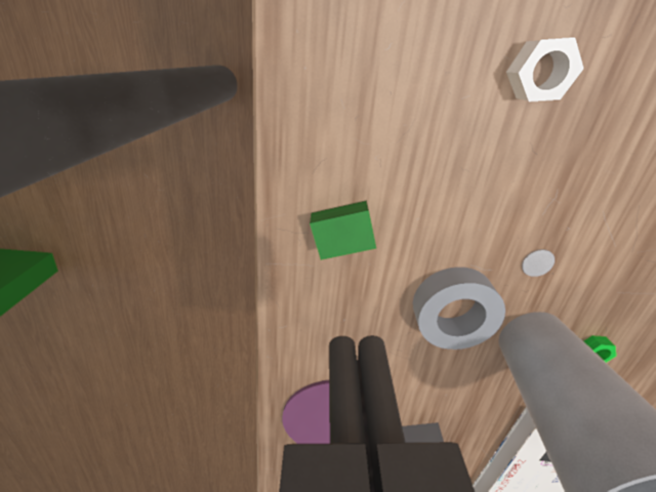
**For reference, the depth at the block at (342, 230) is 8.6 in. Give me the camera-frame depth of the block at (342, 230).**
8.6 in

